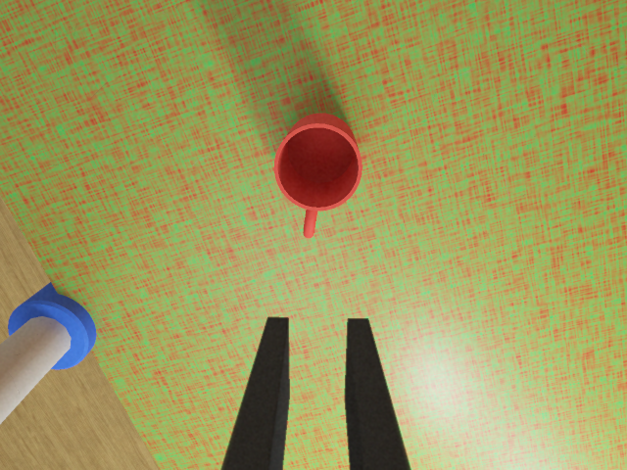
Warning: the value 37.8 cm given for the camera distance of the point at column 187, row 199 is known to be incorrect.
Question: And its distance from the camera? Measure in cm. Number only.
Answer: 44.5

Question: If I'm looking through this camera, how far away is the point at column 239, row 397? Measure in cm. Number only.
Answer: 53

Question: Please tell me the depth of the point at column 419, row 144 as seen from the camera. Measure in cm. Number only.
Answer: 41.7

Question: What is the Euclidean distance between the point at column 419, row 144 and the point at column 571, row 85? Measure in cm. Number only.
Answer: 14

